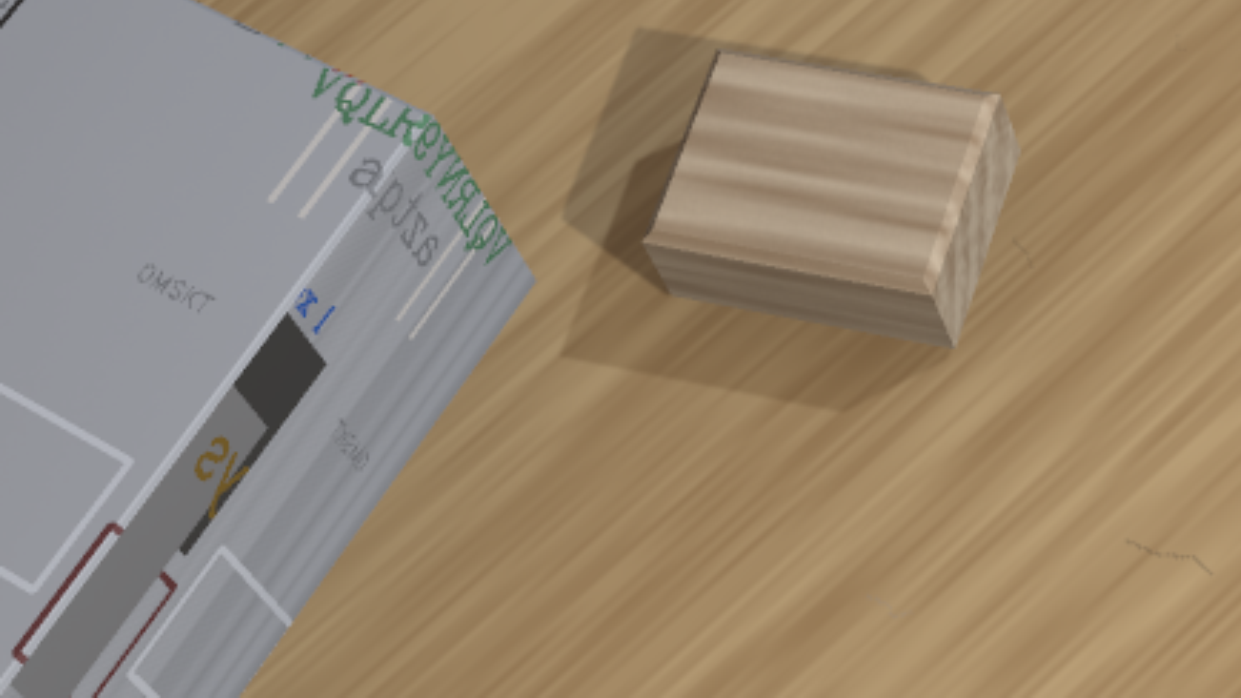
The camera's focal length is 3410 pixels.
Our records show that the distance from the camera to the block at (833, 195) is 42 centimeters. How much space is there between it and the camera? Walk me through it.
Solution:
Depth = 42.0 cm (as stated)
So the depth is 42.0 cm.
